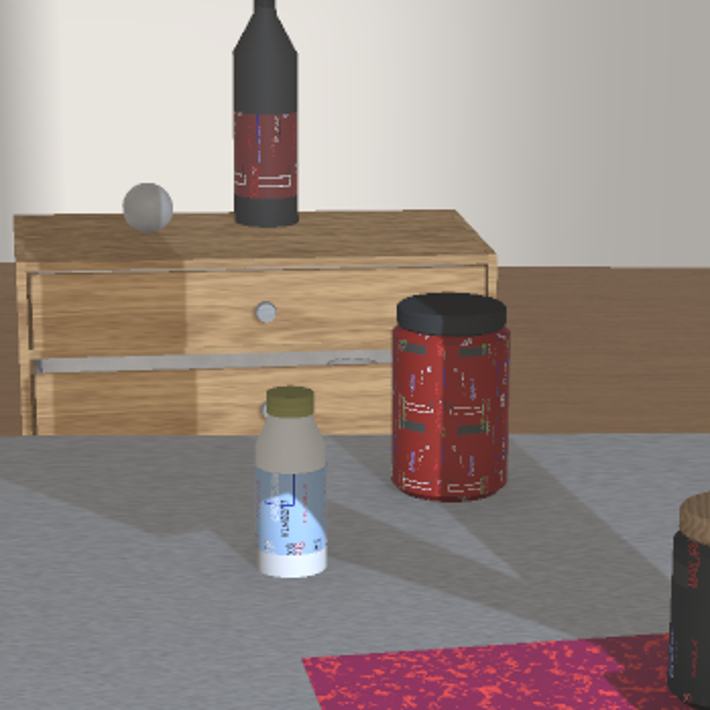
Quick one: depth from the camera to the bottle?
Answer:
1.53 m
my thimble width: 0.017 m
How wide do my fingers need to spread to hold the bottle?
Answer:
0.04 m
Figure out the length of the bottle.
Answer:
0.12 m
